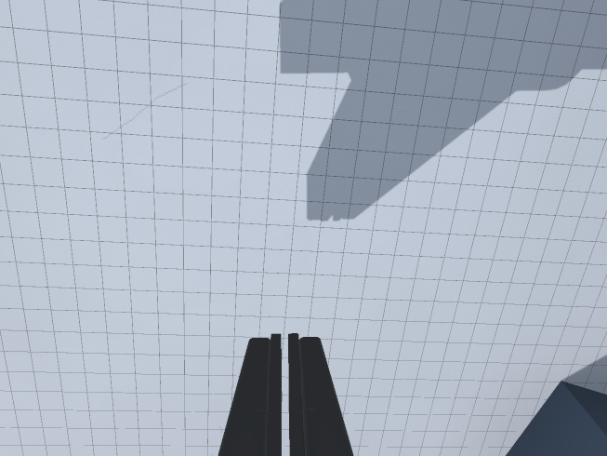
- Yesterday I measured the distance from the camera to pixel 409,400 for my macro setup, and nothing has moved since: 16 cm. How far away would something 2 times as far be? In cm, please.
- 32 cm.
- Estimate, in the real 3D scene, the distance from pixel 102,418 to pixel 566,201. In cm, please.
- About 15.3 cm.
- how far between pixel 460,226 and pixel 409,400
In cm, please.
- About 6.3 cm.
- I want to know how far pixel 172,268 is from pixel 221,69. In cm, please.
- About 5.5 cm.
